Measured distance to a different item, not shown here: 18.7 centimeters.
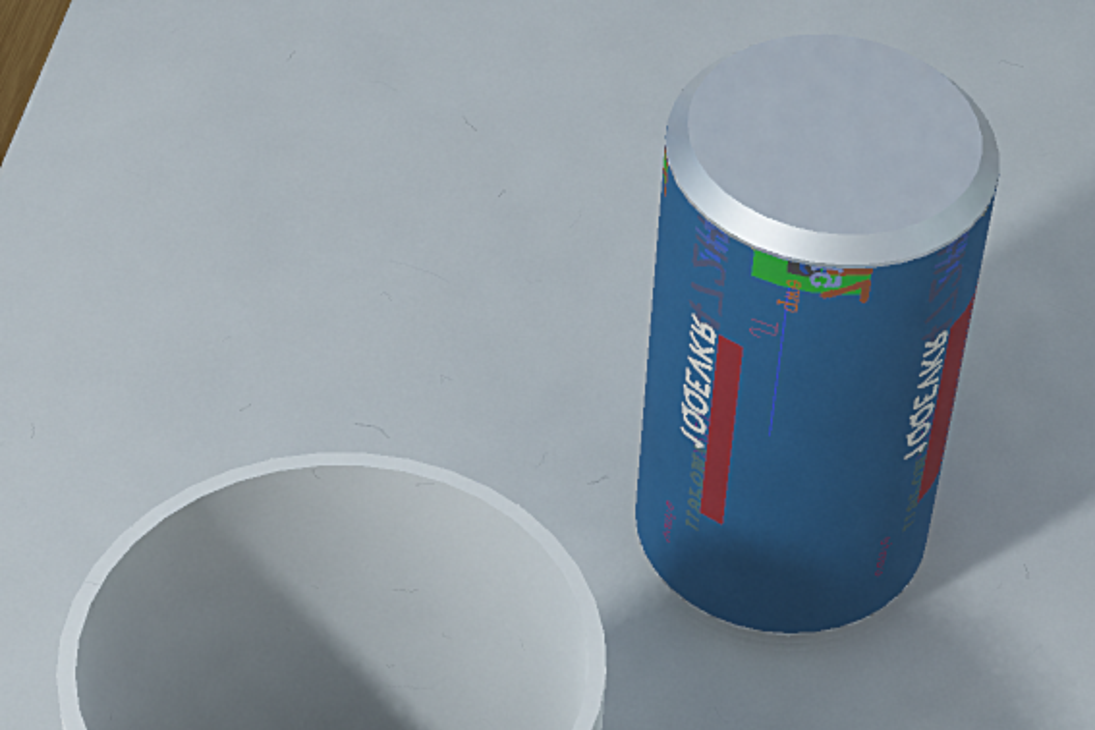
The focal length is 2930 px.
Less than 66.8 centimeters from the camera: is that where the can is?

Yes.

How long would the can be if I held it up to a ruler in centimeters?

13.2 centimeters.

